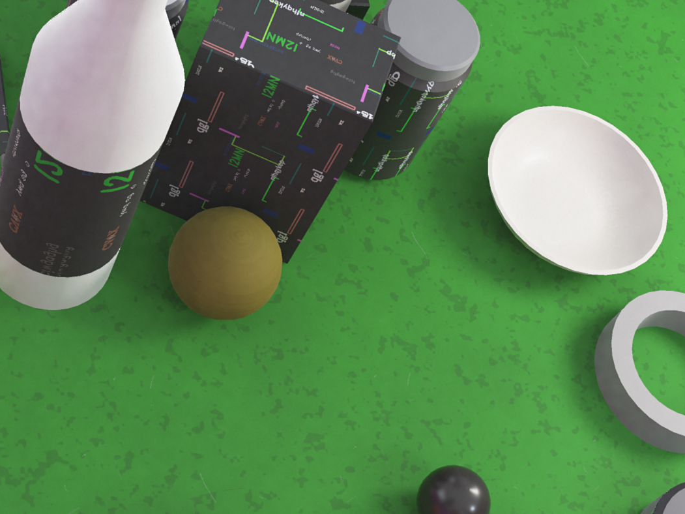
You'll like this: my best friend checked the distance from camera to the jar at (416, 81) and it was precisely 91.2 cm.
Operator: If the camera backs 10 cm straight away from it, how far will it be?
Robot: 101.2 cm
